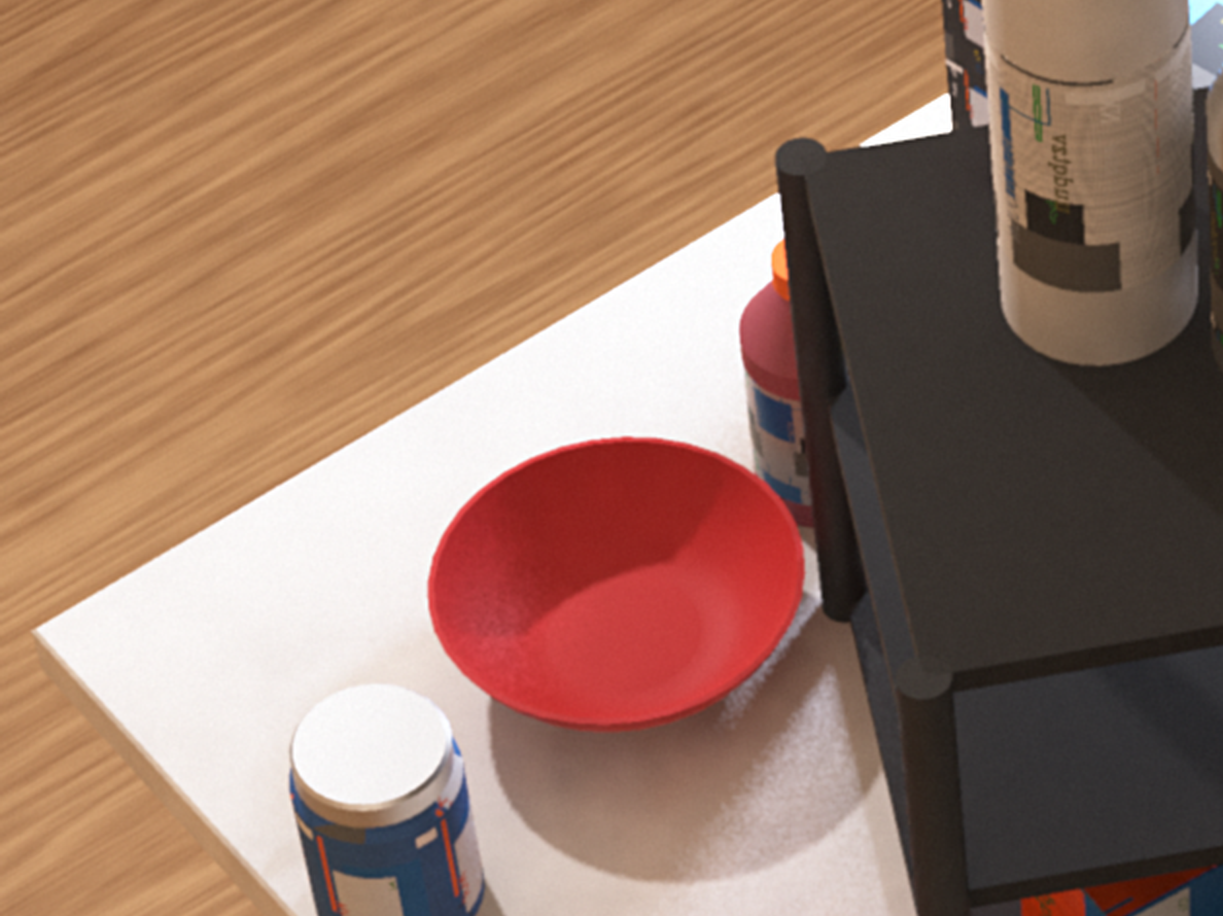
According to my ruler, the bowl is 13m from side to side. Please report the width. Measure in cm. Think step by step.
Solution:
13m can't be right, so I'll go by the picture.
Depth ≈ 255.1 cm
Edges: (428, 584), (802, 584)
Size in the image = 802 − 428 = 374 px
Focal length ≈ 5960 px
Physical size = depth × size in the image ÷ focal length = 255.1 × 374 ÷ 5960 = 16.0 cm
